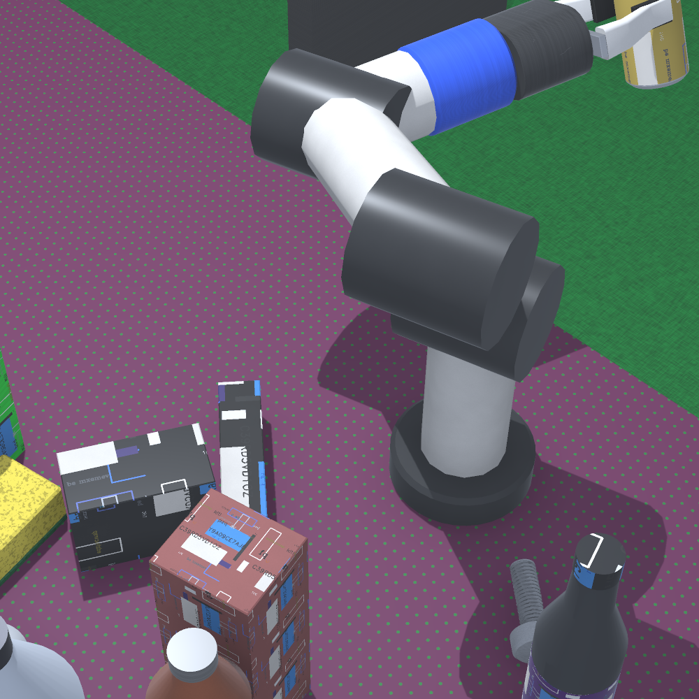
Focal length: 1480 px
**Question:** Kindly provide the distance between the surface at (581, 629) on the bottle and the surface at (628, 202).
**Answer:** 1951 mm

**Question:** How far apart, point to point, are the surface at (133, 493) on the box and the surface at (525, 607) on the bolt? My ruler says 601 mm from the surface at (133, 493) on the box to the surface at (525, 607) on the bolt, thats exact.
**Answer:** 601 mm

